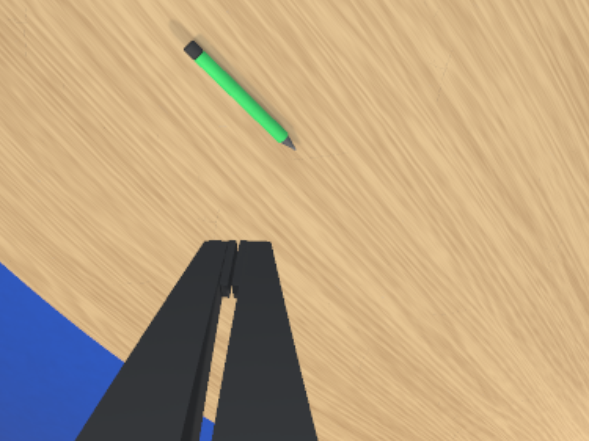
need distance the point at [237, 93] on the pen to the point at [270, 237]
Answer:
Approx. 107 millimeters.
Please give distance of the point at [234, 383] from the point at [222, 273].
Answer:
Approx. 42 millimeters.
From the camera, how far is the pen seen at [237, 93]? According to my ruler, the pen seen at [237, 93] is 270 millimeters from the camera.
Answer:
270 millimeters.
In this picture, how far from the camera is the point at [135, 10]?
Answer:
Approx. 250 millimeters.
